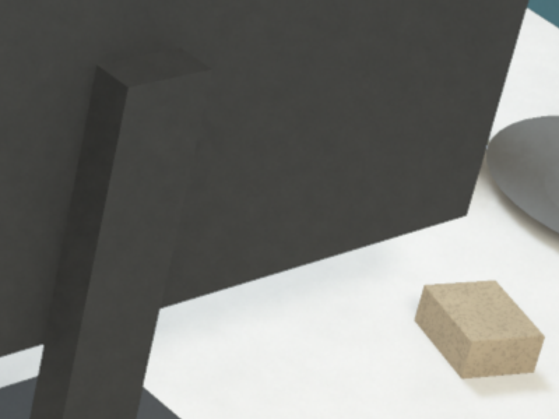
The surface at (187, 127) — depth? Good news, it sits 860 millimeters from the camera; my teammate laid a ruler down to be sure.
860 millimeters.
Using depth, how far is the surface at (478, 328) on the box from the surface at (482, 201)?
176 millimeters.
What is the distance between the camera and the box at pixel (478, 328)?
1099 millimeters.
